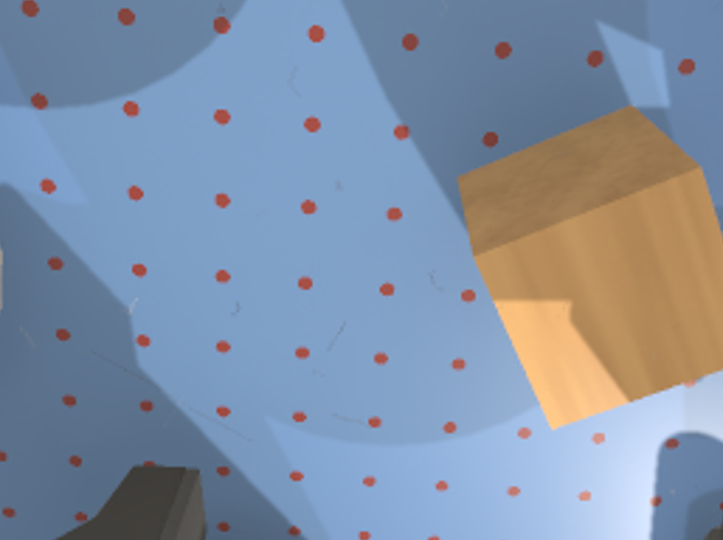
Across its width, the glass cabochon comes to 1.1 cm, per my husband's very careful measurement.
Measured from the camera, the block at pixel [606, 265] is 9 cm away.
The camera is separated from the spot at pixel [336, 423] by 13 cm.
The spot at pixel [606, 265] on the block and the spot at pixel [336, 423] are 6 cm apart.
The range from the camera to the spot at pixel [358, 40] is 10 cm.
